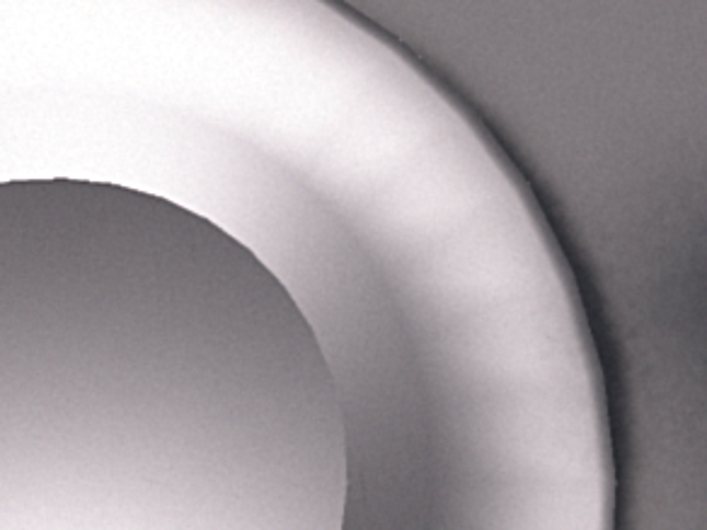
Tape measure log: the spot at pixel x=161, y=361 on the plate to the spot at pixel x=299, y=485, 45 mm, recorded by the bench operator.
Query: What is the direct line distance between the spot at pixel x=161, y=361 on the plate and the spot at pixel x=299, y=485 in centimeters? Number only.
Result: 4.5
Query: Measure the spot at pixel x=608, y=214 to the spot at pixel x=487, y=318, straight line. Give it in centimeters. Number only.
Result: 5.5
